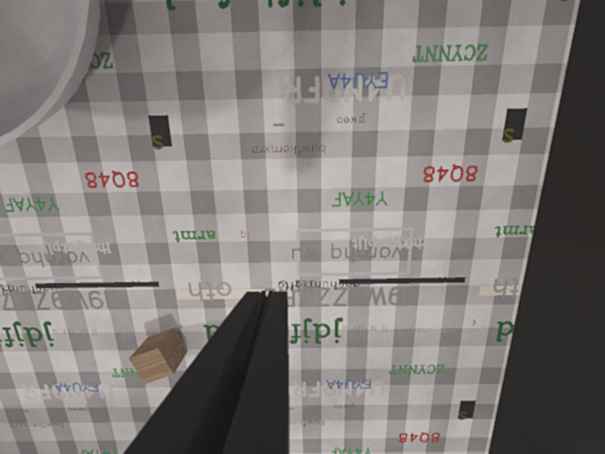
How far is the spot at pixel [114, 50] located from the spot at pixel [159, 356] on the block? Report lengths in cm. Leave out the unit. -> 18.1
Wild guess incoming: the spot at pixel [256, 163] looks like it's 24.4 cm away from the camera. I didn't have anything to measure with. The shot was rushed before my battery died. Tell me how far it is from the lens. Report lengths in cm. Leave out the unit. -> 16
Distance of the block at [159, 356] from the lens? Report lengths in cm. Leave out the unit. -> 16.9
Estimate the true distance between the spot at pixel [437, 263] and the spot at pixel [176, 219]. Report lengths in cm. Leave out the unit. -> 17.2
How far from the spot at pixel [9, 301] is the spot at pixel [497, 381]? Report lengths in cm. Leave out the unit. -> 35.4
